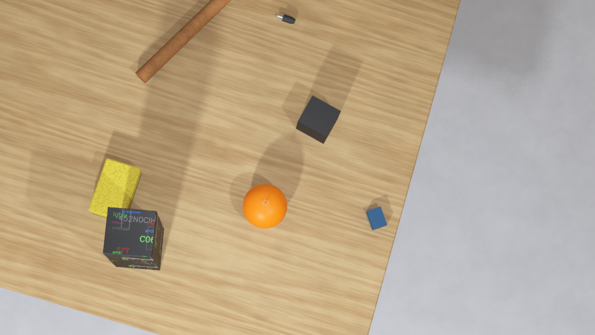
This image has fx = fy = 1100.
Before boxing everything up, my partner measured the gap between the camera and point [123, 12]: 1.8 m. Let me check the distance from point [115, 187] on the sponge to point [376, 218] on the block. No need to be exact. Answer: 0.4 m
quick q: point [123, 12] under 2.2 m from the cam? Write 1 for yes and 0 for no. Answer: 1
